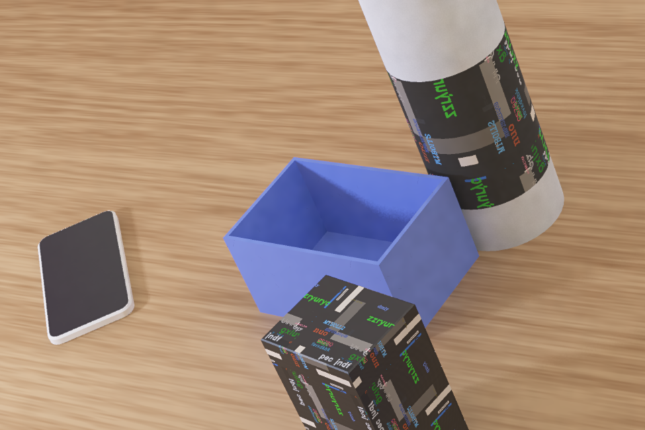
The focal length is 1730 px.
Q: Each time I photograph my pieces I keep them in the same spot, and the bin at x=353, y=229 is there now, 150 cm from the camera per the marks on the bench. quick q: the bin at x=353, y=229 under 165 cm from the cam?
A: Yep
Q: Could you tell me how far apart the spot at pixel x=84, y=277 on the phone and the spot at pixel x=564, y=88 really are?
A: 47.3 cm
